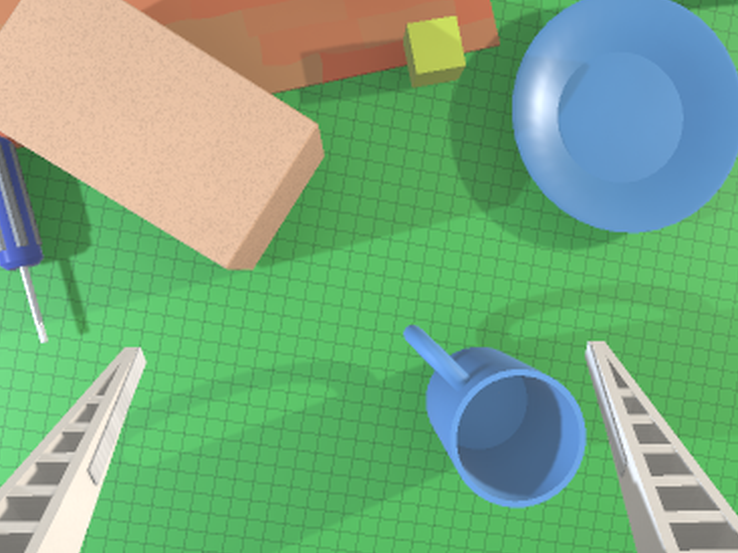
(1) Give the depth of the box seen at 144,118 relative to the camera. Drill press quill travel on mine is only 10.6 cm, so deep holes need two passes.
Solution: Approximately 31.5 cm
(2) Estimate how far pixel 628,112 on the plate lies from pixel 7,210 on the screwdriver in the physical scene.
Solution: Approximately 36.4 cm
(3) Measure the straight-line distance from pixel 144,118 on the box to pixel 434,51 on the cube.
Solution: Approximately 16.2 cm
